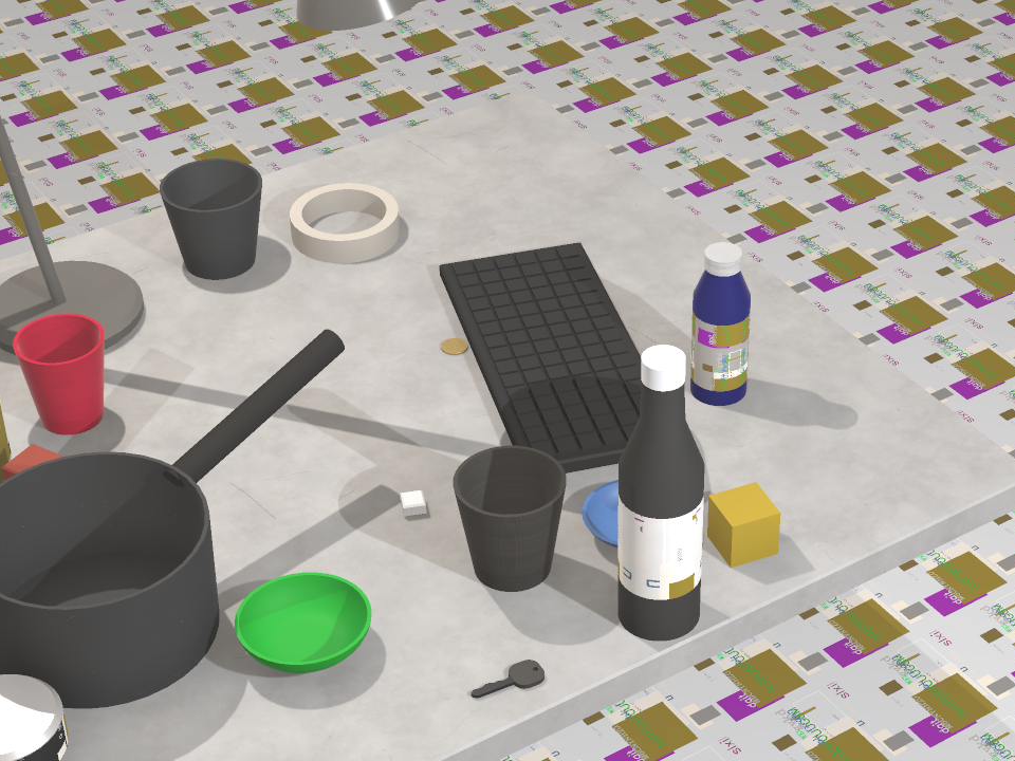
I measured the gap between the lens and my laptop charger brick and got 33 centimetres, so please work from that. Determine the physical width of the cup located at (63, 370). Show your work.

Depth ≈ 177.8 cm
Edges: (23, 374), (103, 374)
Apparent size = 103 - 23 = 80 px
Focal length ≈ 2260 px
True size = depth · apparent size / focal length = 177.8 · 80 / 2260 = 6.3 cm
